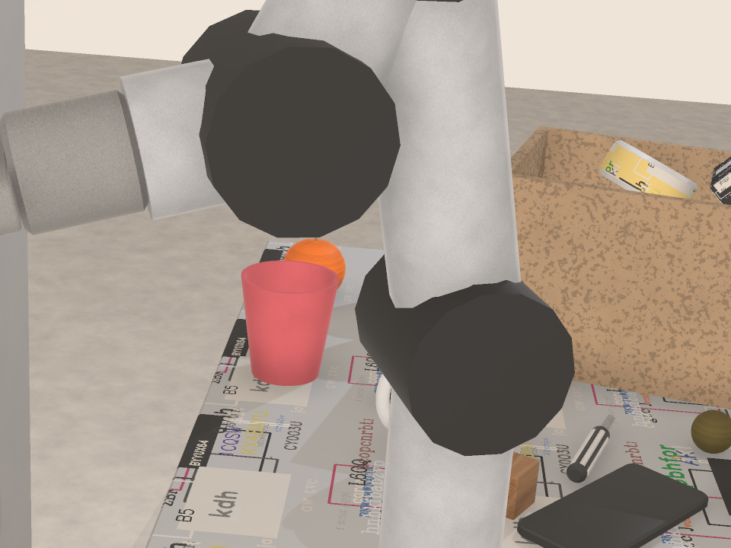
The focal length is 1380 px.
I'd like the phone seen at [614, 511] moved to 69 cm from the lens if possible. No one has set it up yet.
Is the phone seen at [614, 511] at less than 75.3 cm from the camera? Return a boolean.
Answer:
false
